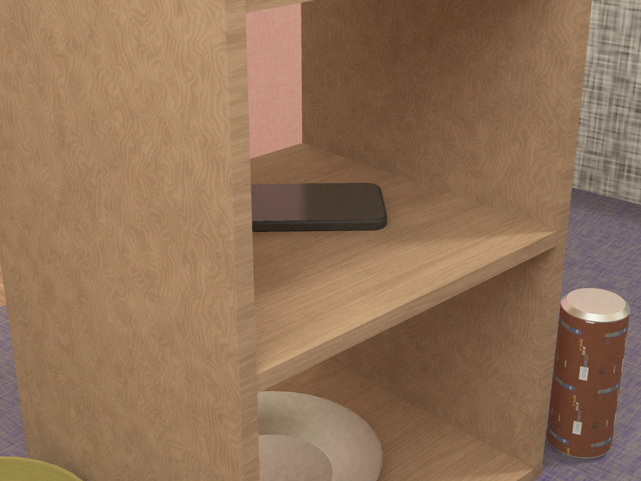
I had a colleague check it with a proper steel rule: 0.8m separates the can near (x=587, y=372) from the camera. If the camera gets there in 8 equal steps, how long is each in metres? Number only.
0.1
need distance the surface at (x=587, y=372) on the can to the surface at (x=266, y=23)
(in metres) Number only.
2.34
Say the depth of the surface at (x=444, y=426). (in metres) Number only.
0.86
